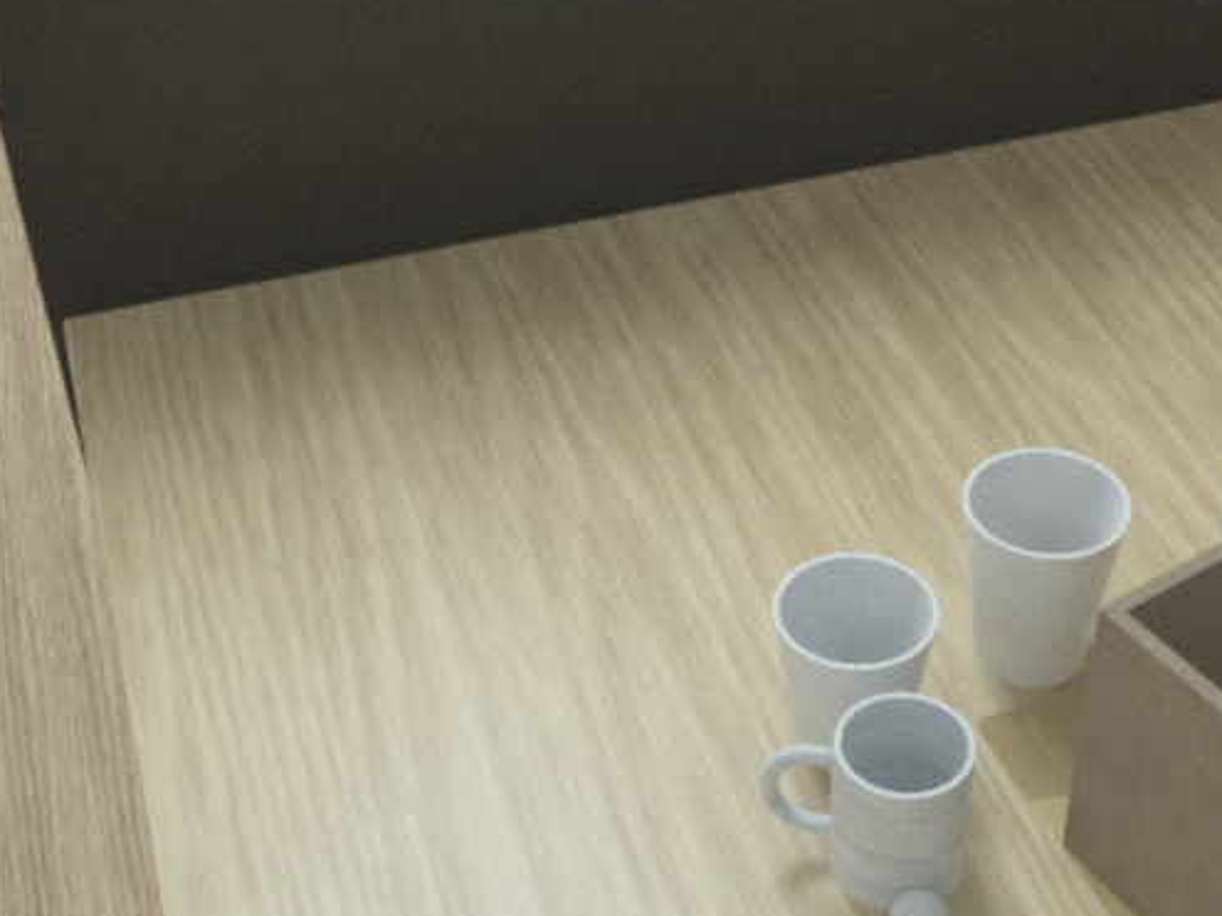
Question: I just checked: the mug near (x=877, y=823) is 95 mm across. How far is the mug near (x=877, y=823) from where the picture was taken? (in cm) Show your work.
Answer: True size = 9.5 cm (from the question)
Edge pixels: (830, 852), (967, 724)
Apparent size = √((967 − 830)² + (852 − 724)²) = 187 px
Focal length ≈ 2080 px
Distance from the camera = focal length × true size ÷ apparent size = 2080 × 9.5 ÷ 187 = 105.7 cm
